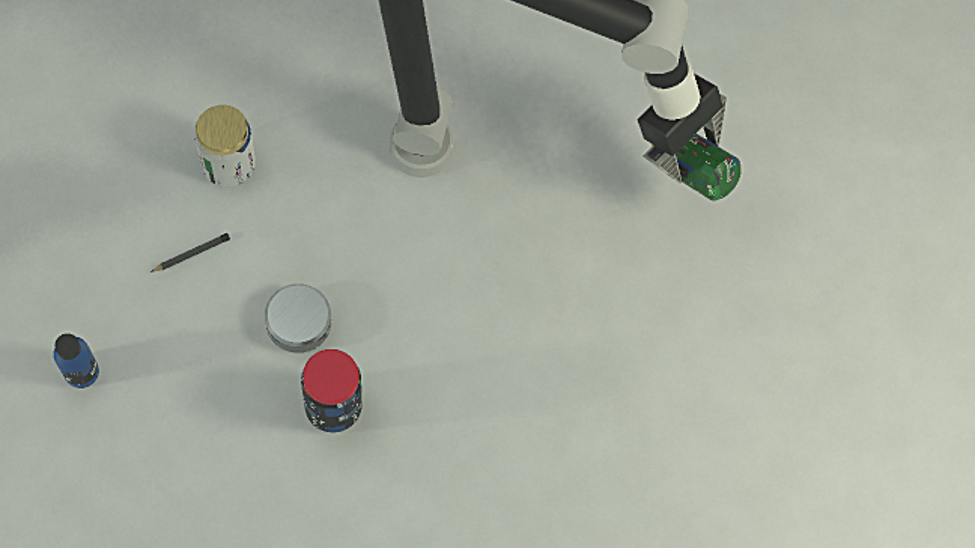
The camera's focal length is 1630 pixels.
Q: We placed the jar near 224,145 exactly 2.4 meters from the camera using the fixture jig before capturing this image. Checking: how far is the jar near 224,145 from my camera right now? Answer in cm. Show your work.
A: Distance from the camera ≈ 240.0 cm (given)
So the depth is 240.0 cm.
